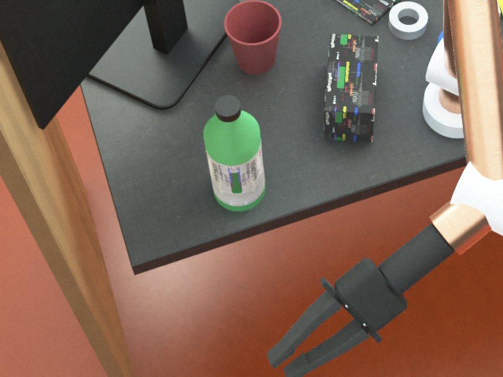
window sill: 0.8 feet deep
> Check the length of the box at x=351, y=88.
0.5 feet
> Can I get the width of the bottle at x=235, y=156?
0.2 feet
